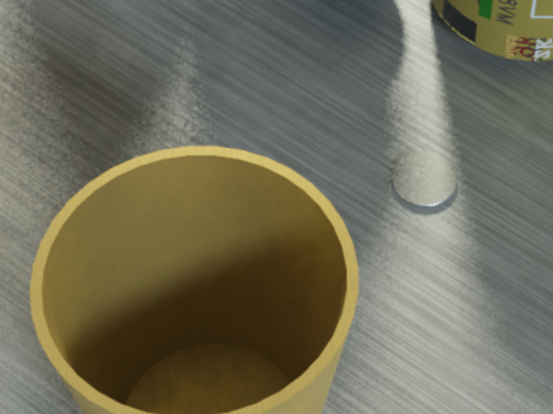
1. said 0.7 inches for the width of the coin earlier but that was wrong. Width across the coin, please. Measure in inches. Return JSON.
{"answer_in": 0.8}
